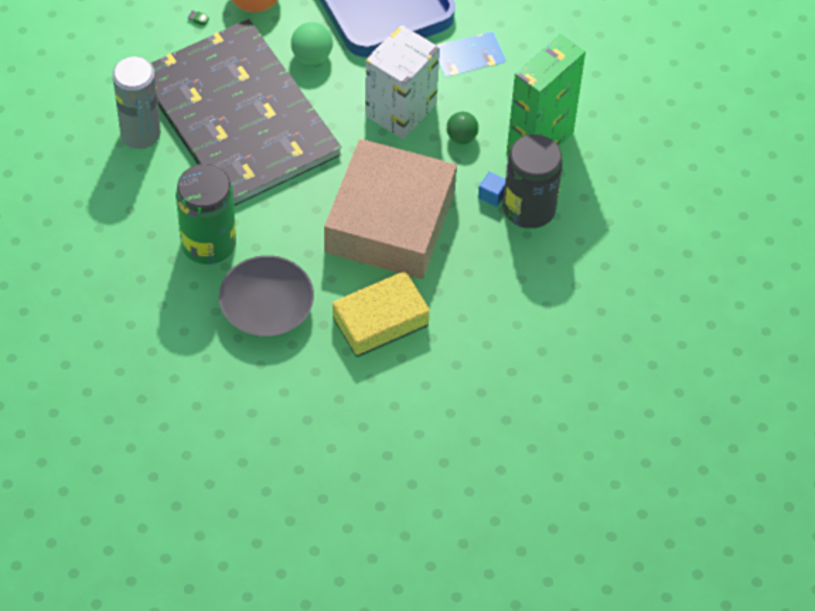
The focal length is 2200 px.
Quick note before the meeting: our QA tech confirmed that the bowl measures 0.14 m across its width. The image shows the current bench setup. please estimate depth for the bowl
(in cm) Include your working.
Physical size = 14.0 cm, as given
Opposite edges: (220, 295), (313, 295)
Size in pixels = 313 - 220 = 93 px
Depth = focal length * physical size / size in pixels = 2200 * 14.0 / 93 = 331.2 cm
